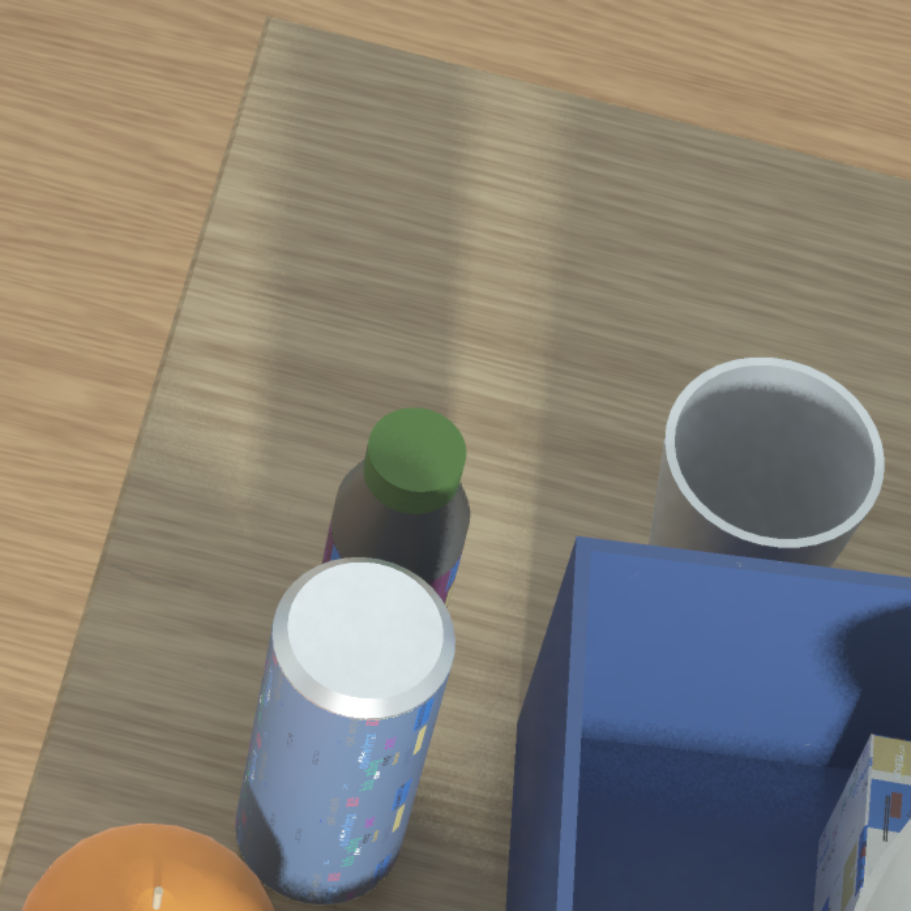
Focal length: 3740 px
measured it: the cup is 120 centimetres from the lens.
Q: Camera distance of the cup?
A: 120 centimetres
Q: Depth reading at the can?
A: 105.1 centimetres
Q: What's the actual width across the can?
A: 5.1 centimetres
